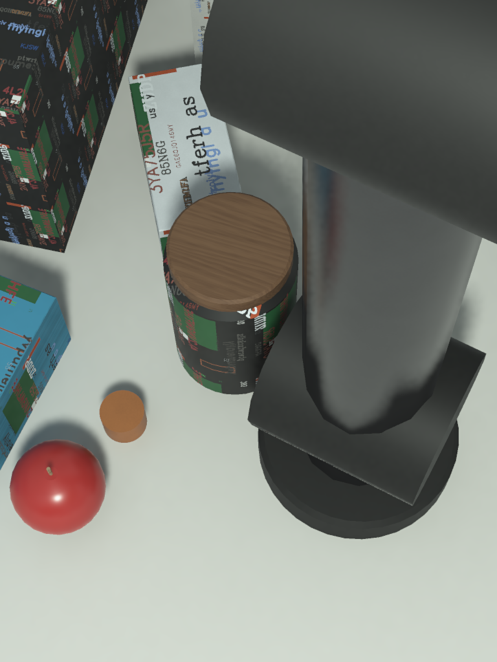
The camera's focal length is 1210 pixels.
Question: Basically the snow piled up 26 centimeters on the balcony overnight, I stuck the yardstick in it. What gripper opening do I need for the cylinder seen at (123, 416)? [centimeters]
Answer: about 3 centimeters

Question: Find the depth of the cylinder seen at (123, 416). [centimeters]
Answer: about 85 centimeters

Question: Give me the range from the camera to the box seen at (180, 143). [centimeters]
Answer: about 89 centimeters

